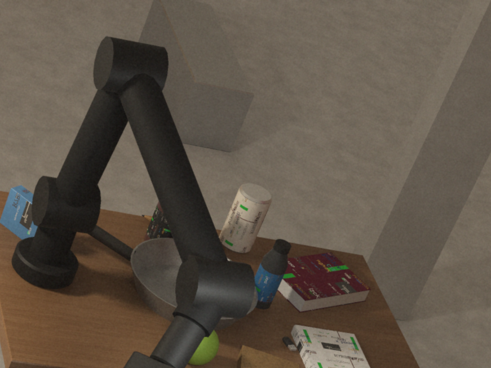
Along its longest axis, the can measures 0.13 meters.
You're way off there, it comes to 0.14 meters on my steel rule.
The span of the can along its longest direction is 0.14 meters.
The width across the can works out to 0.07 meters.
